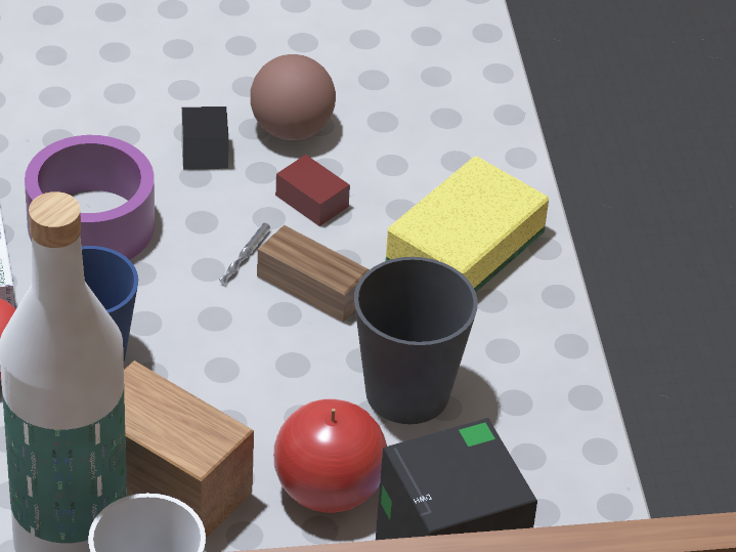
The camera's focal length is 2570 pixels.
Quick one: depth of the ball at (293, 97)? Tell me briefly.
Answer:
Depth: 6.4 feet.
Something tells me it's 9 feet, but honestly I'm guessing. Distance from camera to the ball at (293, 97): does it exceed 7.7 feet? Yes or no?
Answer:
No
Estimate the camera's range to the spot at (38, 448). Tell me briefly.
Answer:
Close to 5.3 feet.
